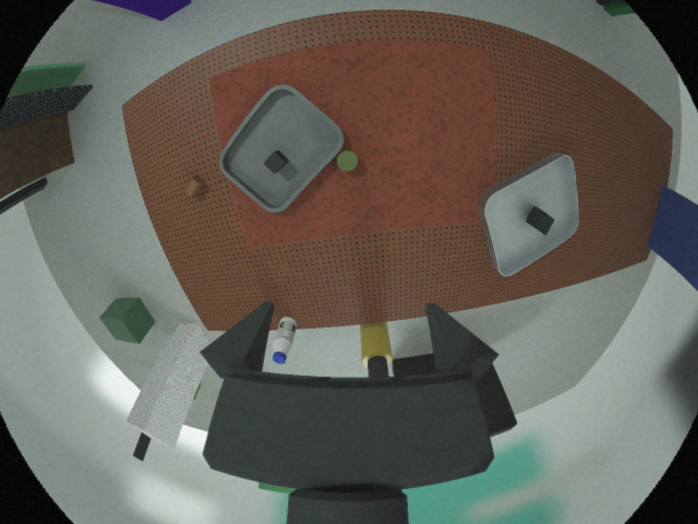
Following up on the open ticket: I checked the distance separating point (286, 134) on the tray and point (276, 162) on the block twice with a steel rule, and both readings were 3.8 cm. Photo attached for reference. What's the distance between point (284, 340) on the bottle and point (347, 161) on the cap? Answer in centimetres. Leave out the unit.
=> 28.3
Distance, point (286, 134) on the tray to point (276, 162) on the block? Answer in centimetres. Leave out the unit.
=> 3.8
